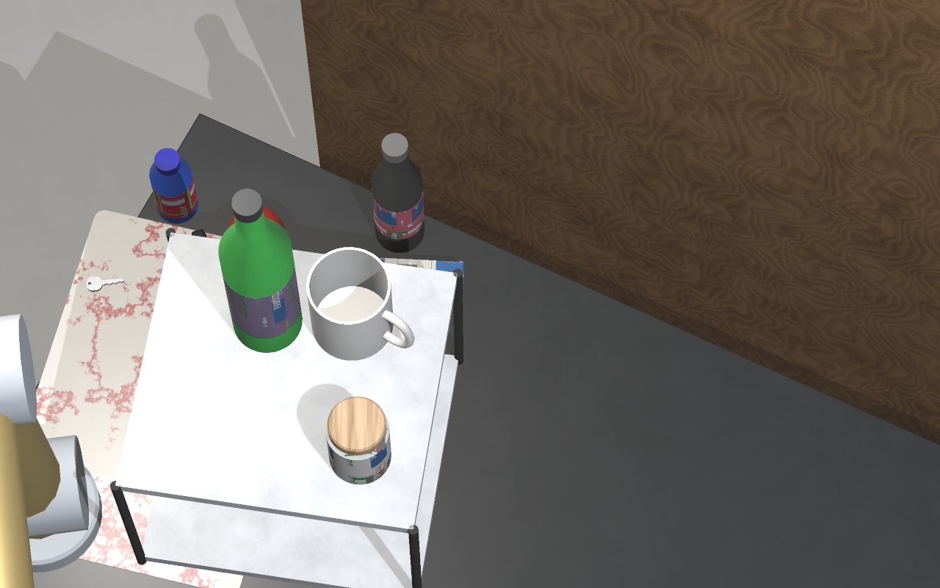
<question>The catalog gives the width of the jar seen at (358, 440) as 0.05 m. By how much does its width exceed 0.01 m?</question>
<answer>0.04 m</answer>
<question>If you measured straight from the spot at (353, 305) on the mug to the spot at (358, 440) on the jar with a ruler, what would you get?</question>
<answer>around 0.17 m</answer>
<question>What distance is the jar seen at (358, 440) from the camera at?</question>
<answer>around 2.18 m</answer>
